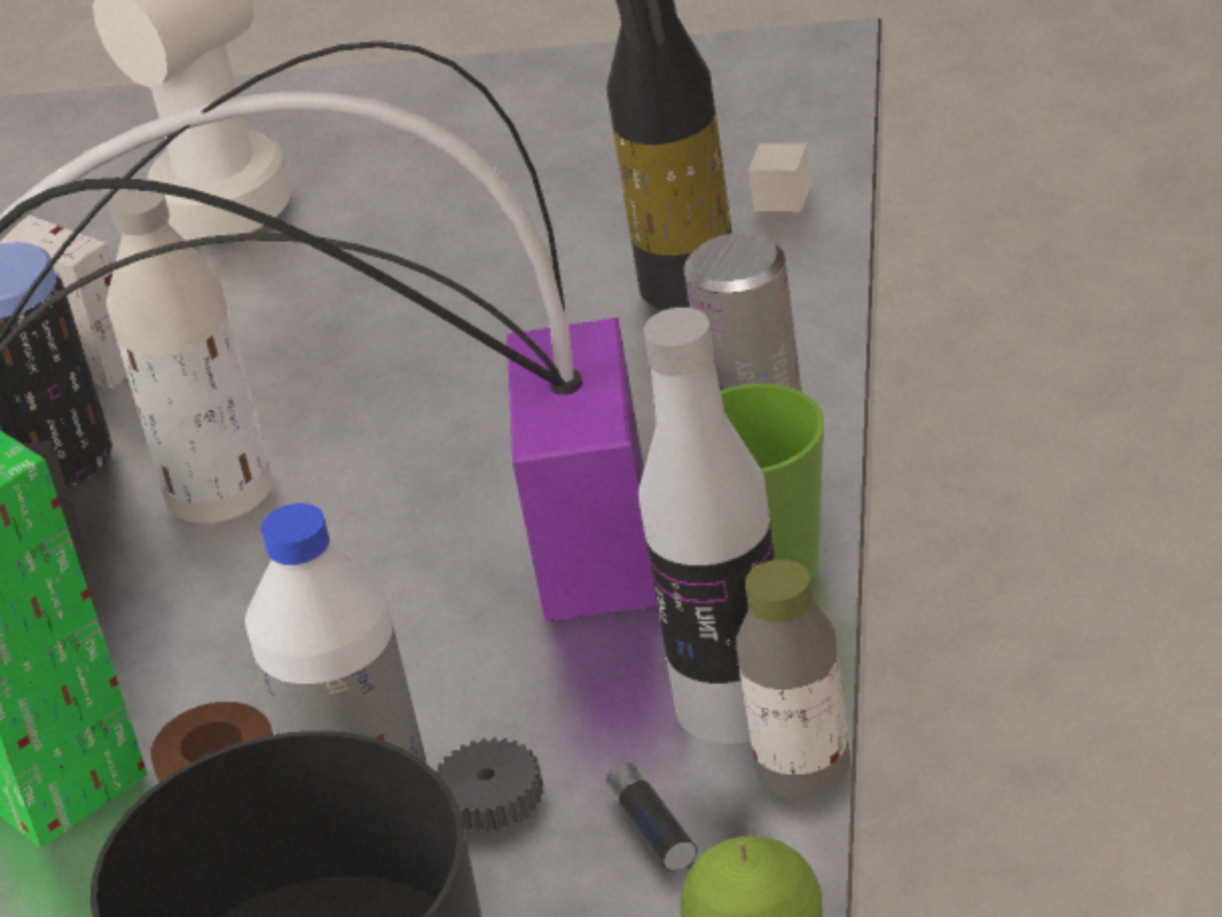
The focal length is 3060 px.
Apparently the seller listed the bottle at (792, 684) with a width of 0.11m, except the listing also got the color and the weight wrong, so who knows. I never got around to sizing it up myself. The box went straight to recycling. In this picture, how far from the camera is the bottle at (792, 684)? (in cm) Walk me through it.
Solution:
Actual size ≈ 4.6 cm
Endpoints: (742, 685), (839, 671)
Size in pixels = √((839 - 742)² + (685 - 671)²) = 98 px
Depth = focal length · actual size / size in pixels = 3060 · 4.6 / 98 = 143.6 cm
